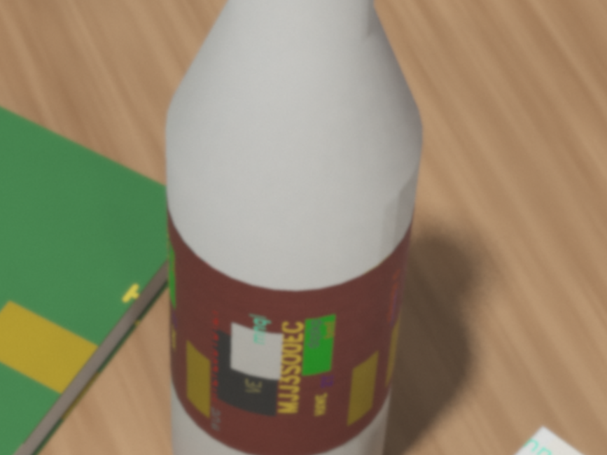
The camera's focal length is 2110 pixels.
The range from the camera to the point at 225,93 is 46.2 cm.
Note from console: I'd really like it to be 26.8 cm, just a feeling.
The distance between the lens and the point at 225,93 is 46.2 cm.
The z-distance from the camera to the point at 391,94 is 47 cm.
